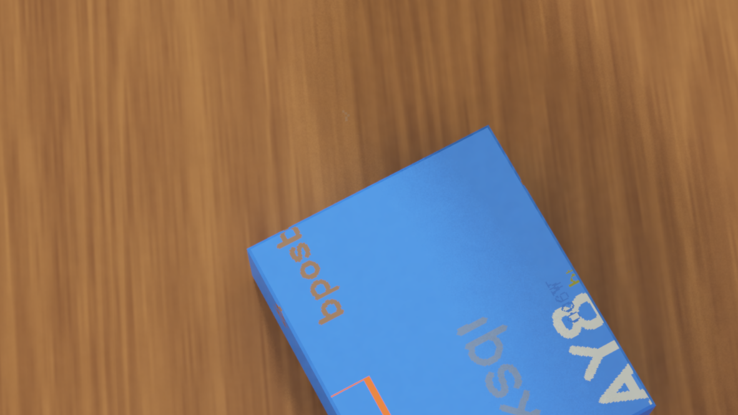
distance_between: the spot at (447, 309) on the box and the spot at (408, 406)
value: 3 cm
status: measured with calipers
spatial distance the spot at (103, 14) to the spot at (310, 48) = 7 cm
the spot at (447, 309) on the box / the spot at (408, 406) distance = 3 cm
